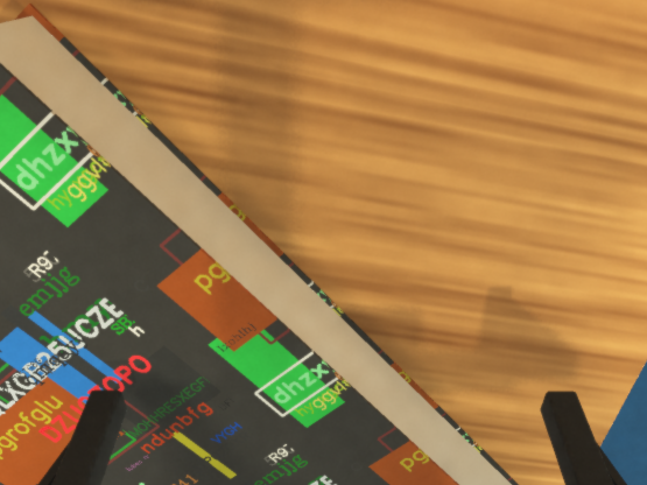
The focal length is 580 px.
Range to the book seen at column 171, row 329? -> Approximately 0.131 metres.
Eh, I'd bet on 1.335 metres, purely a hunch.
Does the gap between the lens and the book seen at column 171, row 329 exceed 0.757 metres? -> no
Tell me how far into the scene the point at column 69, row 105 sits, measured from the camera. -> About 0.119 metres from the camera.
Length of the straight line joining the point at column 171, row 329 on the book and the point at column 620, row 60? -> I get 0.123 metres.
